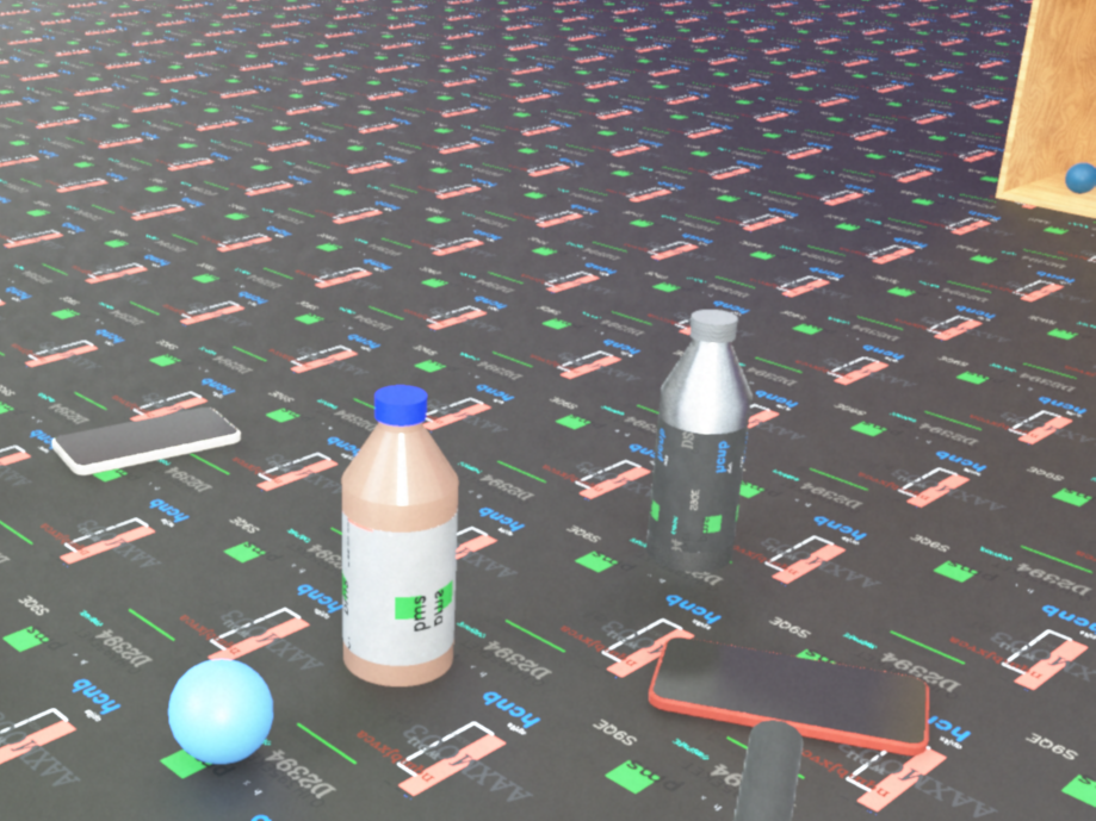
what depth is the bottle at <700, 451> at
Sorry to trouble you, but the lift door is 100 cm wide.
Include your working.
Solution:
Real span ~ 18.2 cm
Edge pixels: (685, 570), (716, 310)
Span in pixels = sqrt((716 - 685)**2 + (570 - 310)**2) = 262 px
Focal length ~ 1490 px
Distance from the camera = focal length * real span / span in pixels = 1490 * 18.2 / 262 = 103.5 cm
